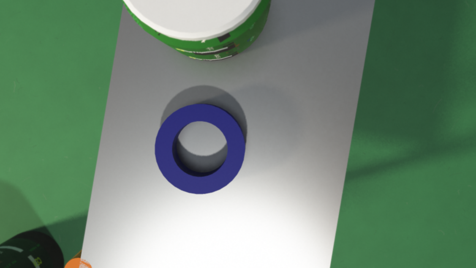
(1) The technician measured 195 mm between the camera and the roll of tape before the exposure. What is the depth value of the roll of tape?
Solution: 195 mm
